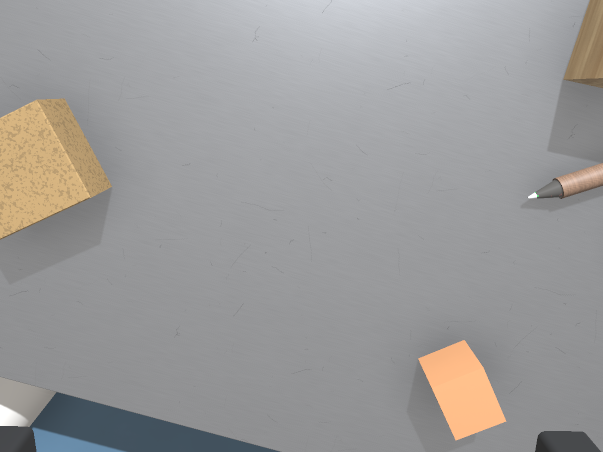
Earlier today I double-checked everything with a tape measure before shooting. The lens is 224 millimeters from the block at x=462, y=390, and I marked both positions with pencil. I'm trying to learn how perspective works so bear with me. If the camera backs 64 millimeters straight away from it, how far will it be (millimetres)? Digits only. 288
